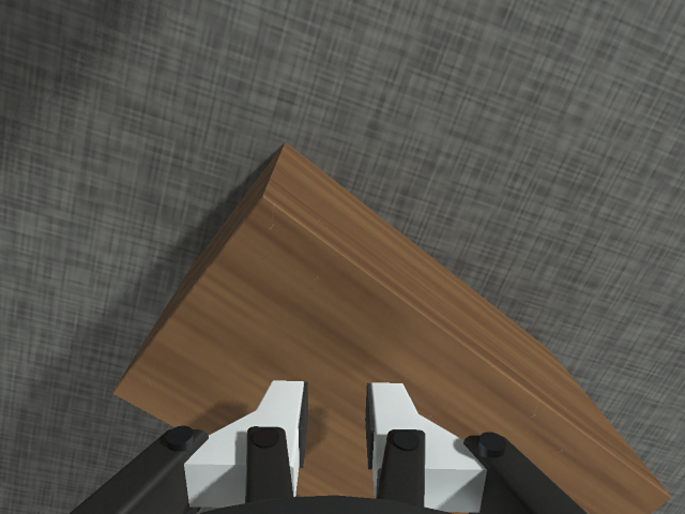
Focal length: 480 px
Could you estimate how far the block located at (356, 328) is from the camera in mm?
111

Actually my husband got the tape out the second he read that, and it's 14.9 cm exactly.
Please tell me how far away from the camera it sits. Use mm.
149

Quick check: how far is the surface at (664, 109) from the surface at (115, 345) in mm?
311

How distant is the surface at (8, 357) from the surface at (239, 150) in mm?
176

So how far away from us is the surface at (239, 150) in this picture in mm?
230

